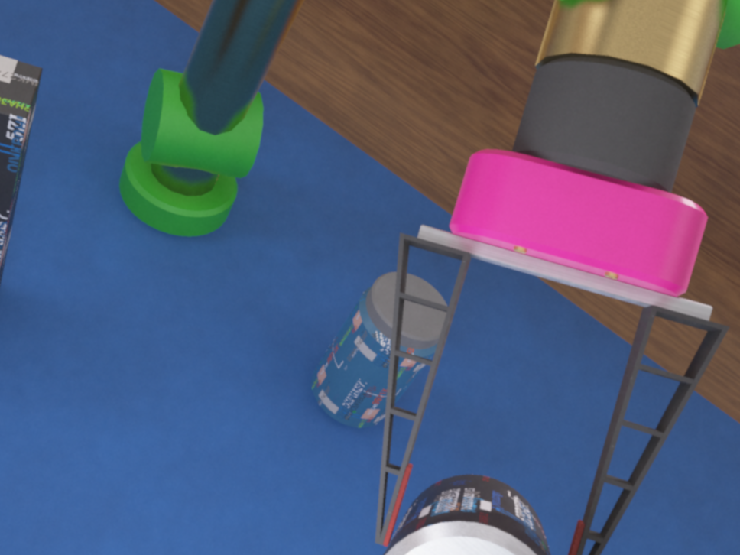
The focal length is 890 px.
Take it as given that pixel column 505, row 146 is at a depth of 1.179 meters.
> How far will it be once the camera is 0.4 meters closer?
It works out to 0.779 meters.
